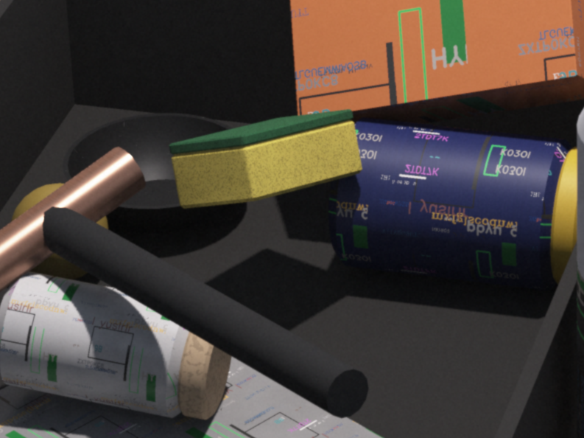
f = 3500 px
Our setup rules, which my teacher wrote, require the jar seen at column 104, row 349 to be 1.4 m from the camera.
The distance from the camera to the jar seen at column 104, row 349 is 1.84 m.
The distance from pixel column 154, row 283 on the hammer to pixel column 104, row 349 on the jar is 0.07 m.
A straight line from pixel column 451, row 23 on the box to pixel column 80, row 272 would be 0.26 m long.
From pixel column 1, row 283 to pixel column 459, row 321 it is 0.28 m.
